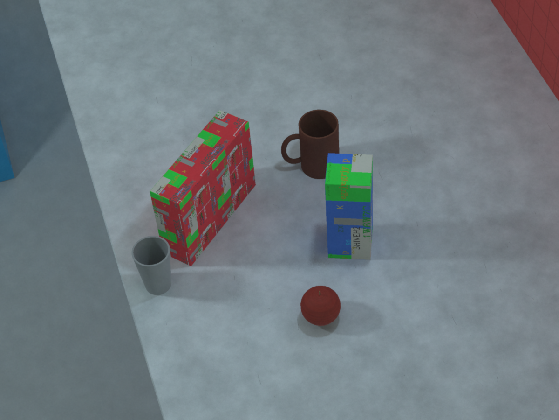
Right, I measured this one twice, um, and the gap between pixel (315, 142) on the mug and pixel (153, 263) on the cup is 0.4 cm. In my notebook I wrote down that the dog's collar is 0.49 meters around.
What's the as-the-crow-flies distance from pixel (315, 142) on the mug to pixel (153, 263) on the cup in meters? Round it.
That 0.4 cm doesn't fit this picture. I'd estimate 0.4 meters.
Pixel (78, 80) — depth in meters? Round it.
About 2.5 meters
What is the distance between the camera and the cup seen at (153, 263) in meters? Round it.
About 2.1 meters
